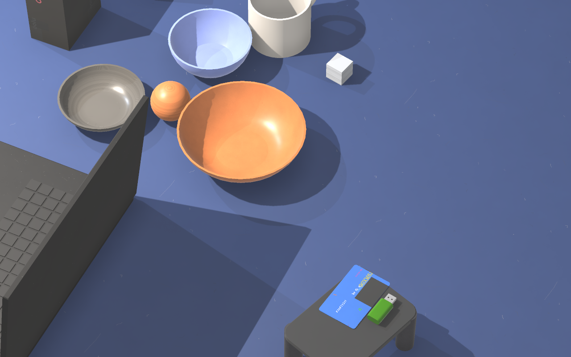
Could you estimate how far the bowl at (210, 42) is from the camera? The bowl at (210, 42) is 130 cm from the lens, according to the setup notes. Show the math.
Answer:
Depth ≈ 130.0 cm (as stated)
So the depth is 130.0 cm.
